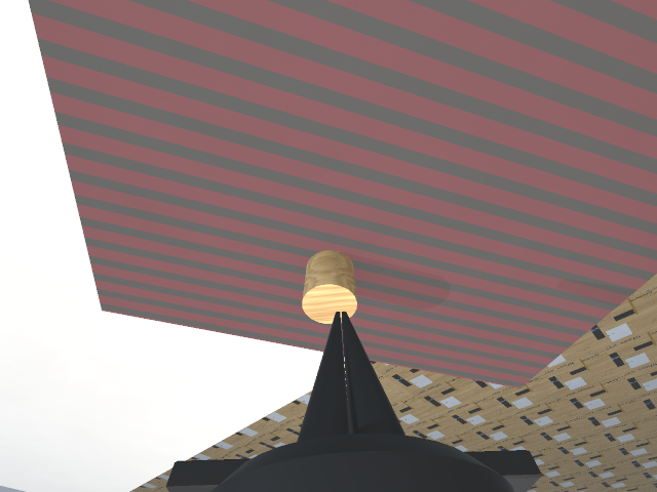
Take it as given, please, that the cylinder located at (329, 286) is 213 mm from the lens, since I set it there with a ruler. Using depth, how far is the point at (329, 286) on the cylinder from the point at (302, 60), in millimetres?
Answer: approximately 149 mm
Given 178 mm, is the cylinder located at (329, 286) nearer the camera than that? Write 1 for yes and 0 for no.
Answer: 0
